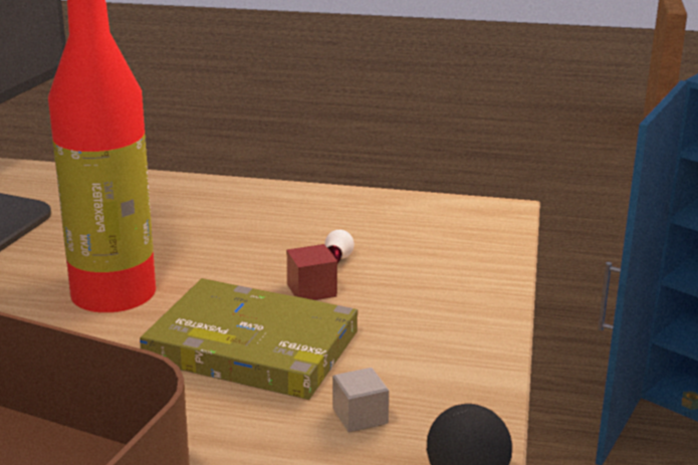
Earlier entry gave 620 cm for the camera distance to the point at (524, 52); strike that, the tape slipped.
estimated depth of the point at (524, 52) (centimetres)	485
